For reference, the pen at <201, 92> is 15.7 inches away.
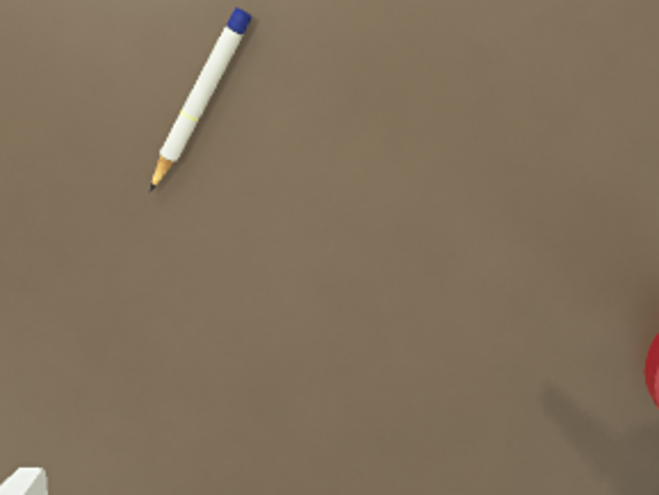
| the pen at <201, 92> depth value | 15.7 inches |
